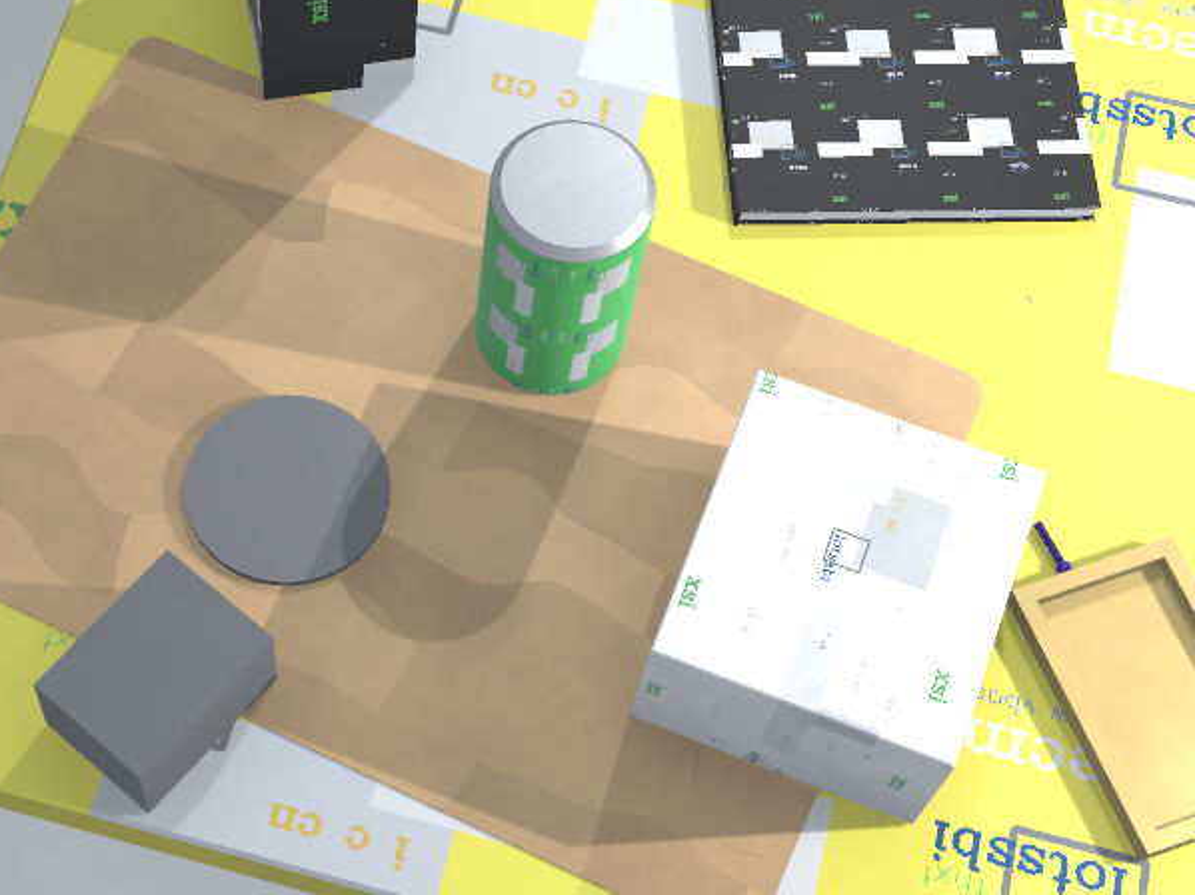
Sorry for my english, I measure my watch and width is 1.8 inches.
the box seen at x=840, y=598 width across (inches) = 4.7
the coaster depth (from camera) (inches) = 39.3
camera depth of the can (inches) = 36.1
